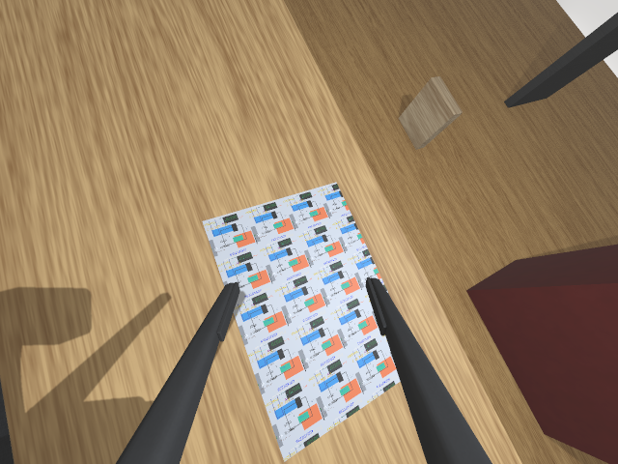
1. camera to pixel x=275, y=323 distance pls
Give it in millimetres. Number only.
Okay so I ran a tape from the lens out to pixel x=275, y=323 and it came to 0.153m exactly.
153
